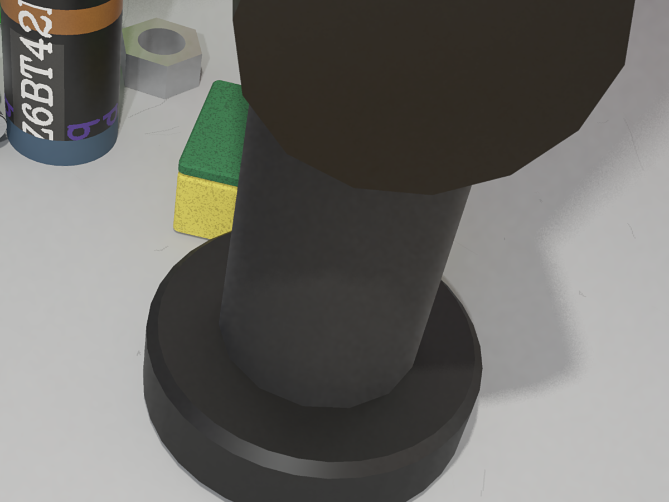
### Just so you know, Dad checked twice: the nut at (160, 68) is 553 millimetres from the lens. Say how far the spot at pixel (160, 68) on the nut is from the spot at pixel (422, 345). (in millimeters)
219

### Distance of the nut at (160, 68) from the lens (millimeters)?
553

